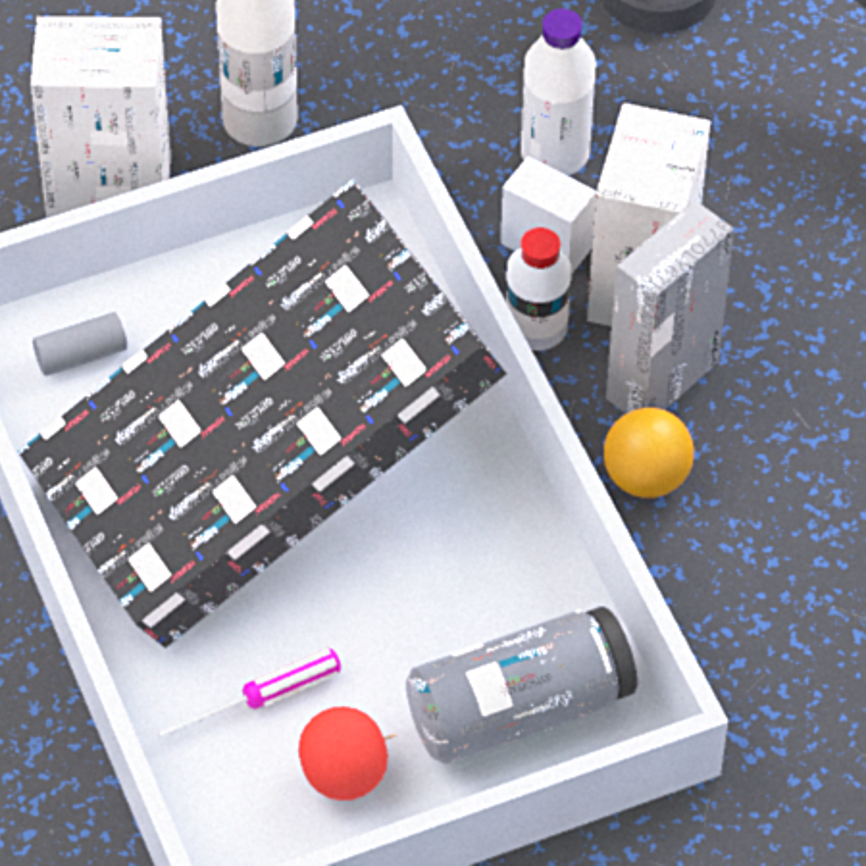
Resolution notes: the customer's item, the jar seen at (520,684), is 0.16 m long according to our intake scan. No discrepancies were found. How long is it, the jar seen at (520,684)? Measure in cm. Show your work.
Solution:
True span ≈ 16.0 cm, as given
So the length is 16.0 cm.
